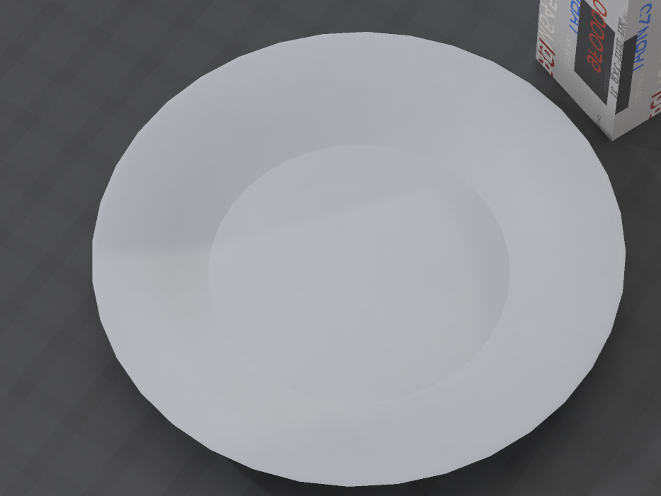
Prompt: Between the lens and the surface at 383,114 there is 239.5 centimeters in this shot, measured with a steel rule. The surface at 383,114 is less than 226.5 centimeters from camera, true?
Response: No

